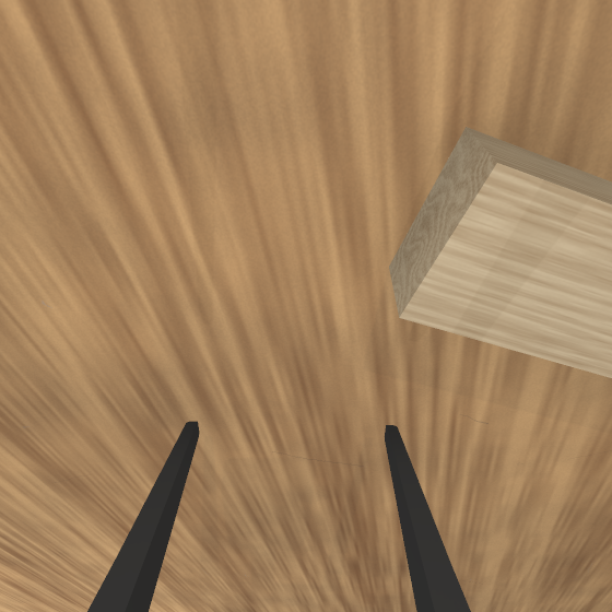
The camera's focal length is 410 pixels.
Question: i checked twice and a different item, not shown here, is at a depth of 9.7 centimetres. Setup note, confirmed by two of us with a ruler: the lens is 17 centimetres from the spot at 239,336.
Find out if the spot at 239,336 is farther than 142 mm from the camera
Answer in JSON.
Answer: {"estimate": true}

